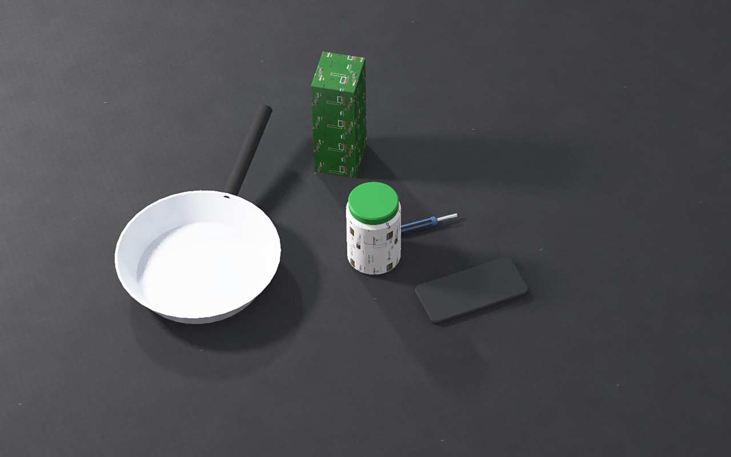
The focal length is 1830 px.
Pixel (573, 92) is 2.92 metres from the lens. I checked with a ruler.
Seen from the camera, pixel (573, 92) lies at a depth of 2.92 metres.
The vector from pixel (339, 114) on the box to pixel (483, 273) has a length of 0.32 metres.
